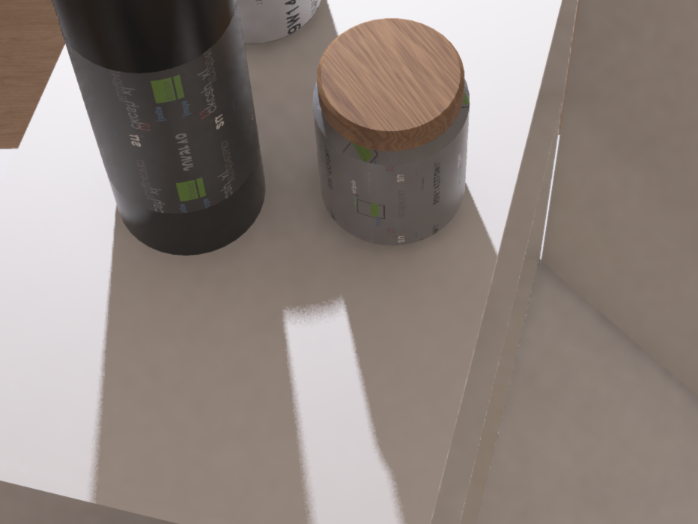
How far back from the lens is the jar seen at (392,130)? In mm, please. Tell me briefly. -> Around 672mm.
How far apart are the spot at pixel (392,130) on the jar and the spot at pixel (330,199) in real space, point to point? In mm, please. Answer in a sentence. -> I get 81mm.
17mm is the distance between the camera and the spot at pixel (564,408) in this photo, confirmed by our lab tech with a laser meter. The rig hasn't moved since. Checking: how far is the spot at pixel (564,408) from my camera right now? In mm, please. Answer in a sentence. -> It looks closer to 1226mm, so I'd double-check that 17mm.
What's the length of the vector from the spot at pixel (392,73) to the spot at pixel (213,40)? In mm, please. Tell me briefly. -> Close to 95mm.
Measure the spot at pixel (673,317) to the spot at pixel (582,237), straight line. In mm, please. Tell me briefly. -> Just about 97mm.
